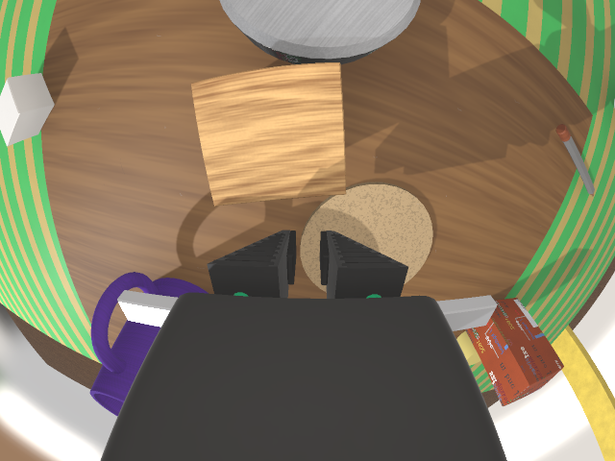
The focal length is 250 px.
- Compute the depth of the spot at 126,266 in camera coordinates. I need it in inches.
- That's 6.6 inches.
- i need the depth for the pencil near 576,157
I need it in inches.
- Roughly 4.5 inches from the viewpoint.
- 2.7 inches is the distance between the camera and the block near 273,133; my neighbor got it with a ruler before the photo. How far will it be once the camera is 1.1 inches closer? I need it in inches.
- It works out to 1.6 inches.
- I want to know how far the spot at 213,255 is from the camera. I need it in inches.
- That's 6.1 inches.
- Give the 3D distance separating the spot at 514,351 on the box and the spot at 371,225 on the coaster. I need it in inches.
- Straight line: 6.3 inches.
